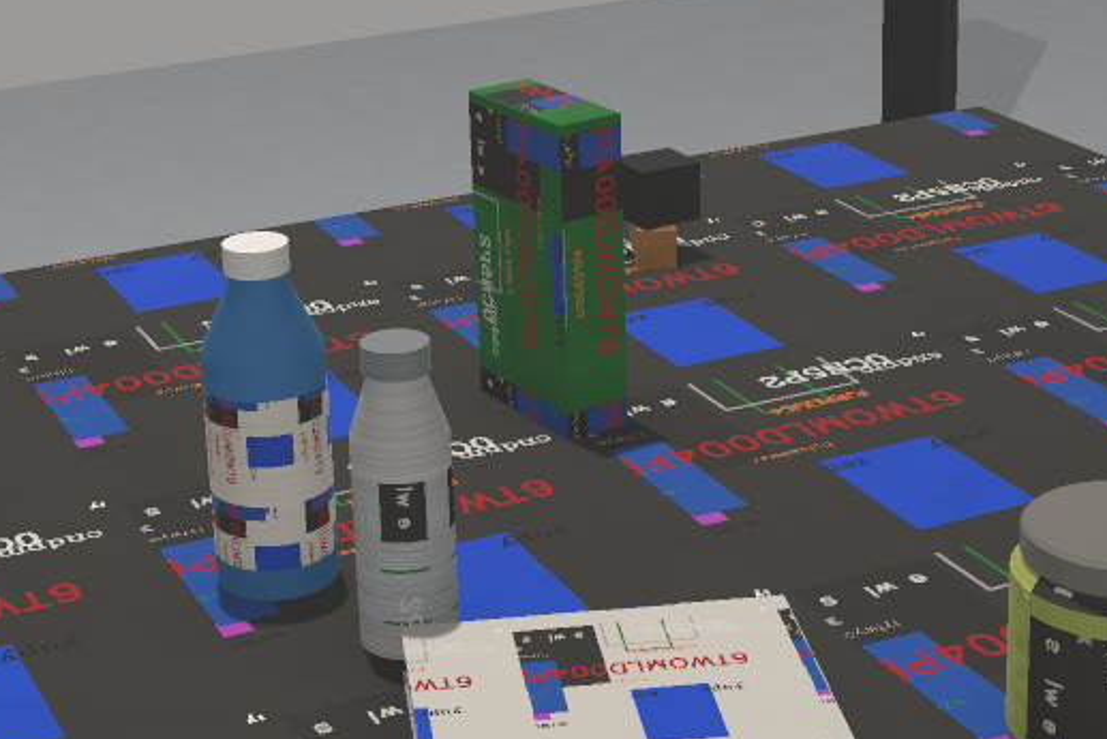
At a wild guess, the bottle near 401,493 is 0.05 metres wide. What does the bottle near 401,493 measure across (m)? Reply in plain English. Around 0.043 m, I'd say.
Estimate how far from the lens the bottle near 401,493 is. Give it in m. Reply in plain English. I'd say 1.068 m.
